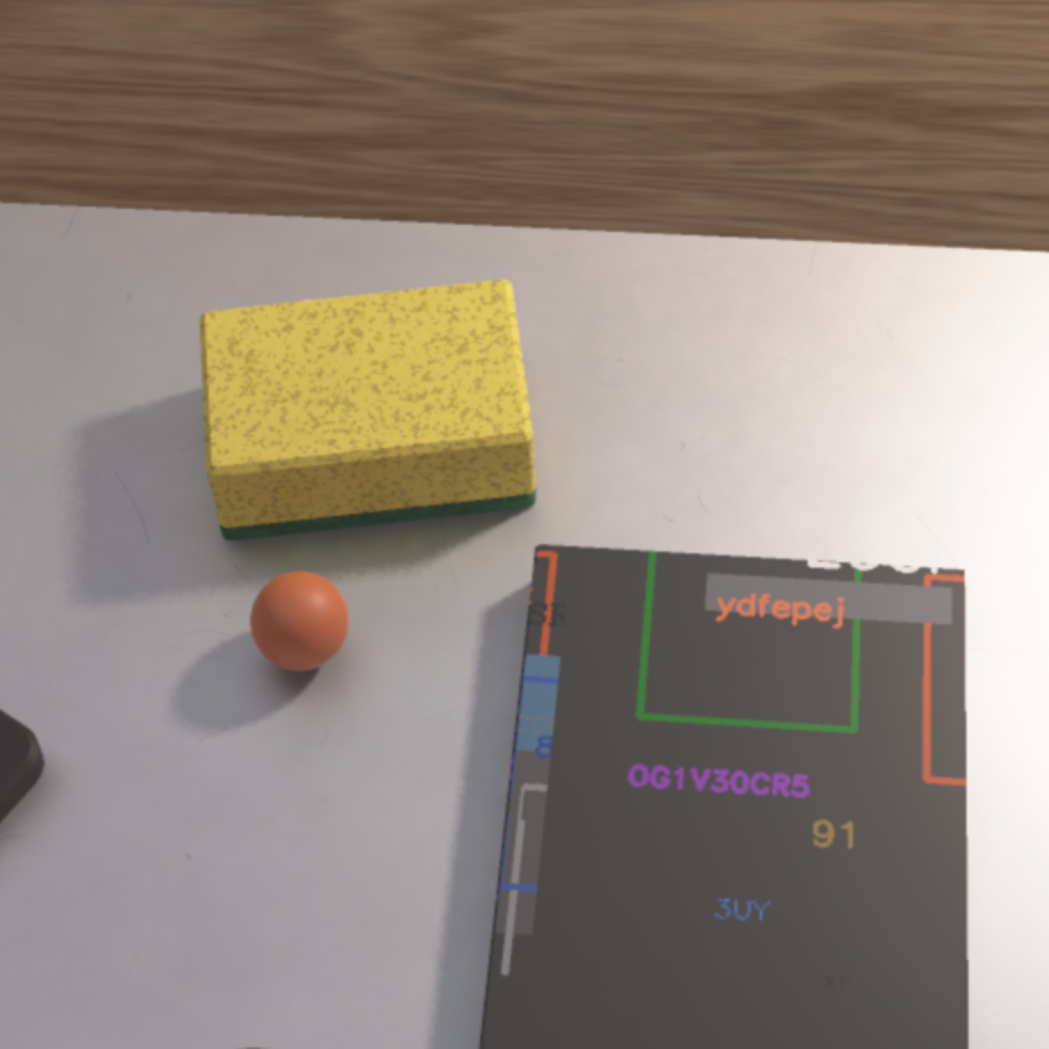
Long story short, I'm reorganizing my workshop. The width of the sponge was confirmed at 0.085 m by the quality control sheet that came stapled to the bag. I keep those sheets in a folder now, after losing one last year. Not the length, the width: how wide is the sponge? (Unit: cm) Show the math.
Real size: about 8.5 cm (as stated)
There's nothing to calculate: the width is 8.5 cm.
